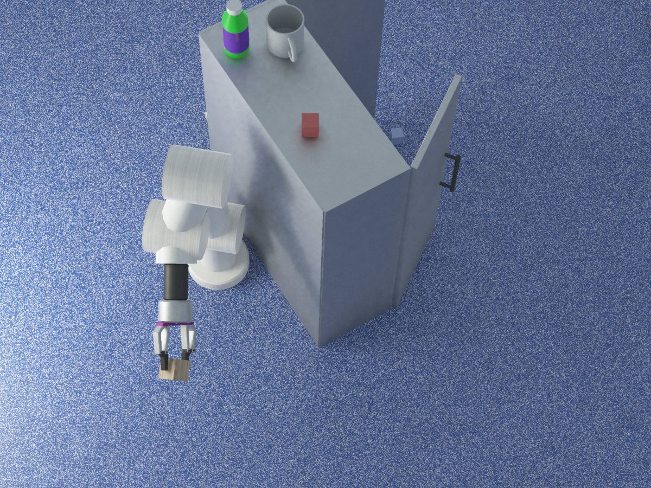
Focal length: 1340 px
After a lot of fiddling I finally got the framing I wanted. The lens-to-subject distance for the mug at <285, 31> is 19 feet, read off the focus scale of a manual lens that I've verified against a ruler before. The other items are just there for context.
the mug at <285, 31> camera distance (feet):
19
